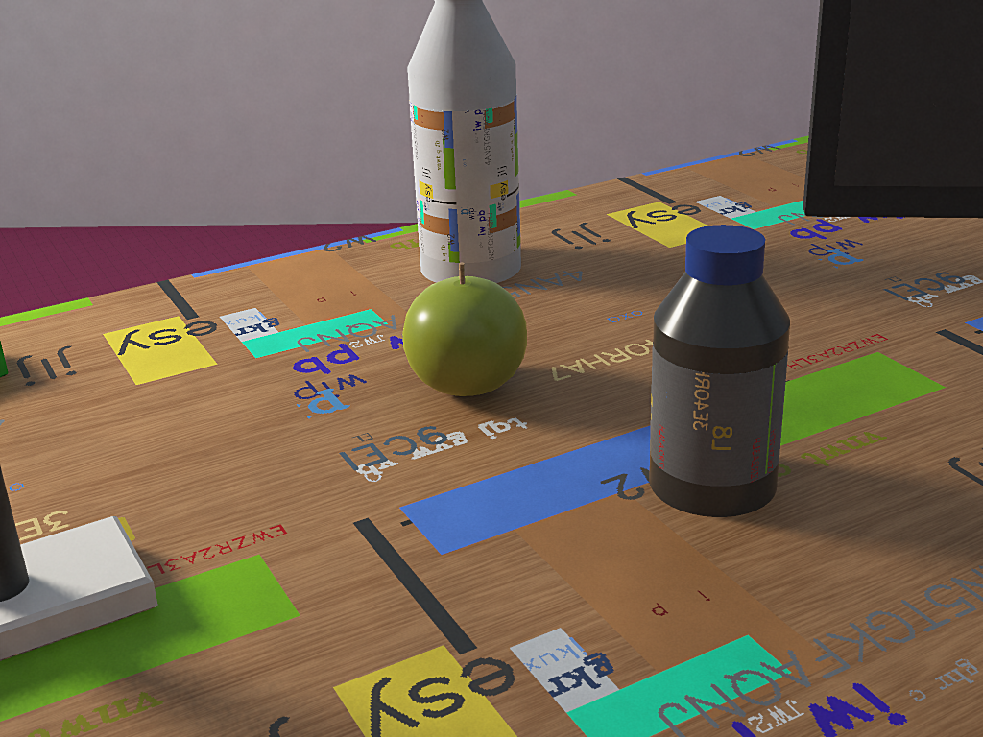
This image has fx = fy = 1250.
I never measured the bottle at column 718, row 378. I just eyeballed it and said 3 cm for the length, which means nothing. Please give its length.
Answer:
12 cm
